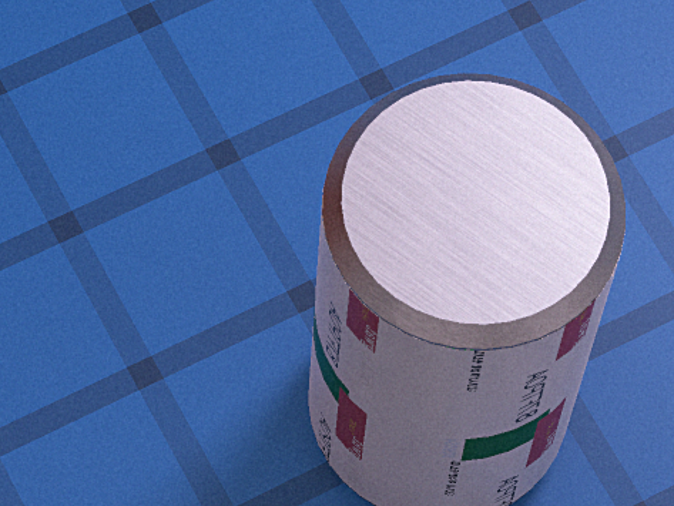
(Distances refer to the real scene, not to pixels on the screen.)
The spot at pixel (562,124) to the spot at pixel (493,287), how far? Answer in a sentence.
That's roughly 4.2 centimetres.
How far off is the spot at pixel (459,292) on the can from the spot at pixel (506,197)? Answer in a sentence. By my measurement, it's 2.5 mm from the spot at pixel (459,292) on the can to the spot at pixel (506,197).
About 2.5 centimetres, going by the photo. Is 2.5 mm a typo?
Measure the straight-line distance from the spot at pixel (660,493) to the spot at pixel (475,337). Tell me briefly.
13.3 centimetres
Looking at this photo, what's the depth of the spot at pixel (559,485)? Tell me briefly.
70.9 centimetres, roughly.
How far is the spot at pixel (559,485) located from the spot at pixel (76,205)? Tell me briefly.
roughly 14.6 centimetres
